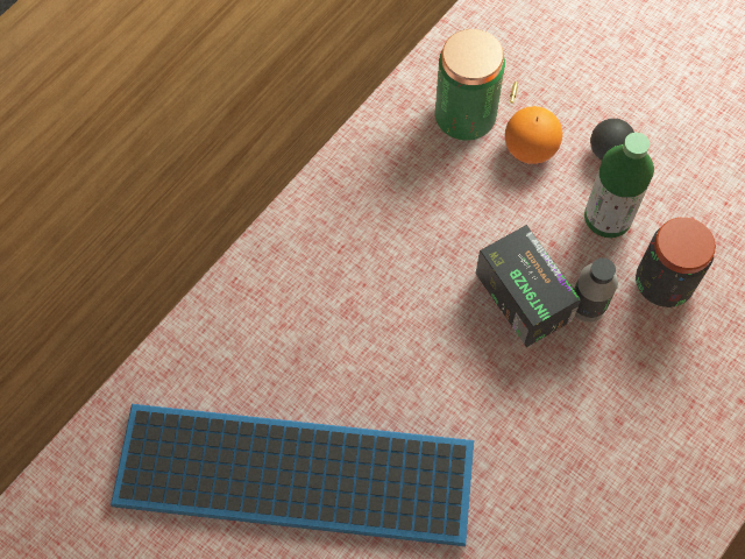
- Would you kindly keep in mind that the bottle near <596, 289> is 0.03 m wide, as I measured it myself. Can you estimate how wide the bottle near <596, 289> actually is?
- According to the information above, 0.03 m.
